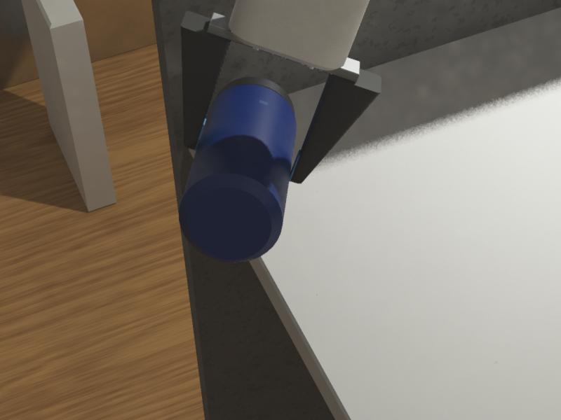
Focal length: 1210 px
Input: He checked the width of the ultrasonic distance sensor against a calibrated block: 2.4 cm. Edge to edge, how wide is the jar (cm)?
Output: 5.9
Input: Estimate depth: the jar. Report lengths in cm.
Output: 70.1
